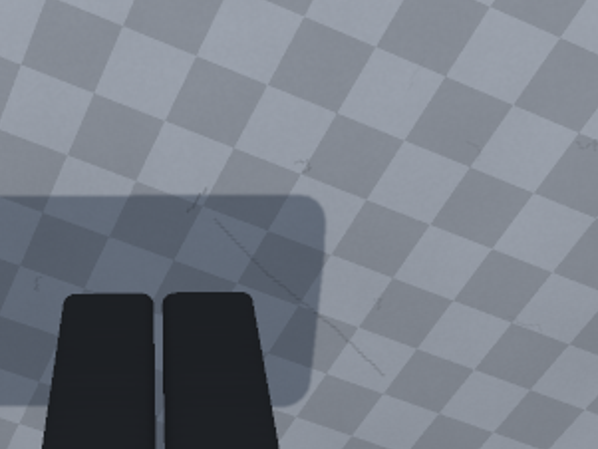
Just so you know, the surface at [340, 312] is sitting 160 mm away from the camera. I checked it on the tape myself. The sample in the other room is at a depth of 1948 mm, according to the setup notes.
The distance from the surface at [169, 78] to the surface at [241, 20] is 15 mm.
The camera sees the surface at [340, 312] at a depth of 160 mm.
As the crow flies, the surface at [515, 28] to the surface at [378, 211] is 38 mm.
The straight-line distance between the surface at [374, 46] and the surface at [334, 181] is 25 mm.
